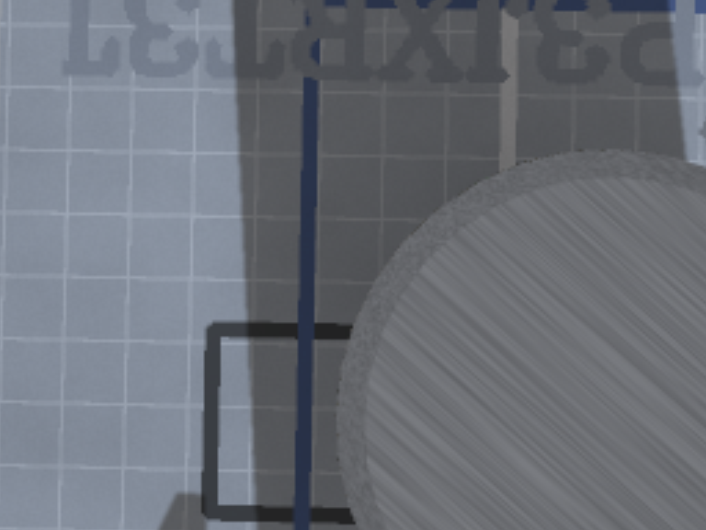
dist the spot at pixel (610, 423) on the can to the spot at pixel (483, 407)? The Euclidean distance from the spot at pixel (610, 423) on the can to the spot at pixel (483, 407) measures 1.7 centimetres.
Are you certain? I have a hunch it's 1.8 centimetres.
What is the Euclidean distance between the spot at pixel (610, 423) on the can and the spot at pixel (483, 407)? Between the spot at pixel (610, 423) on the can and the spot at pixel (483, 407), the distance is 1.7 centimetres.
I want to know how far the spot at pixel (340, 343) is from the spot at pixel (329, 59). Straight-line distance, the spot at pixel (340, 343) to the spot at pixel (329, 59): 6 centimetres.
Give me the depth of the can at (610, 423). The z-distance from the camera to the can at (610, 423) is 18.8 centimetres.
